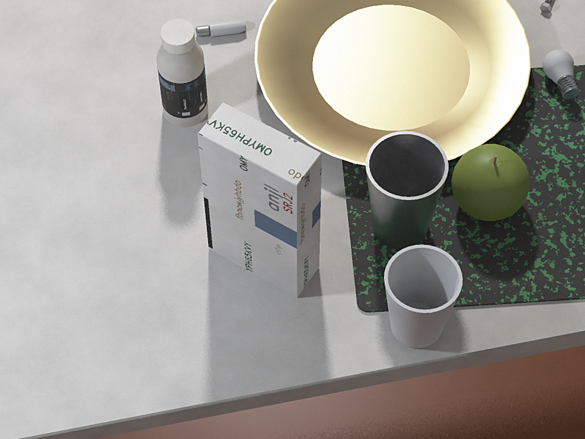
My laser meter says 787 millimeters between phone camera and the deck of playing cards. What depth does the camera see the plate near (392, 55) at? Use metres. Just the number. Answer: 1.49
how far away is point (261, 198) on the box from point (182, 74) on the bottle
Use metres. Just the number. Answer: 0.19
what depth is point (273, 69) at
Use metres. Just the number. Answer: 1.46
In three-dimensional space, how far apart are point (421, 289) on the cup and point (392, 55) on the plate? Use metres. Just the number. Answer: 0.27
